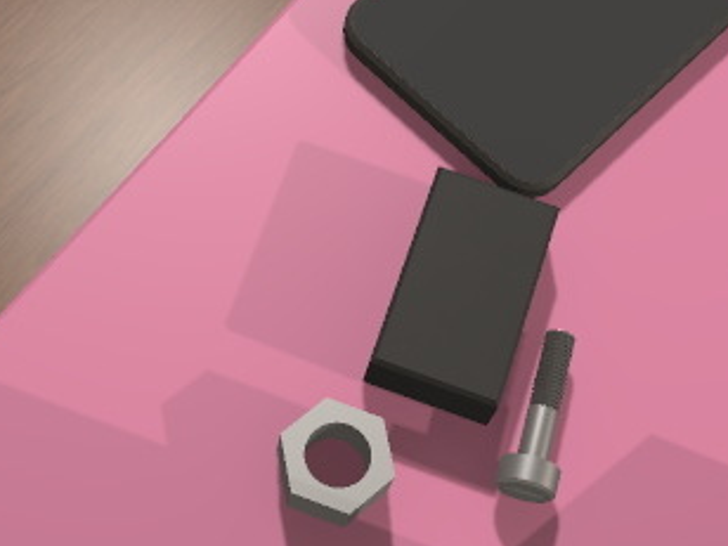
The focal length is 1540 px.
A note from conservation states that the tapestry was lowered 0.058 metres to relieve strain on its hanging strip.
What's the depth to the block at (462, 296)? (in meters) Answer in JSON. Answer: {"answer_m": 0.389}
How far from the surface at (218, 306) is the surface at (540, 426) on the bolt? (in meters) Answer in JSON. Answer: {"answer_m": 0.088}
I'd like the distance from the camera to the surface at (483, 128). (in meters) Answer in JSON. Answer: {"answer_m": 0.419}
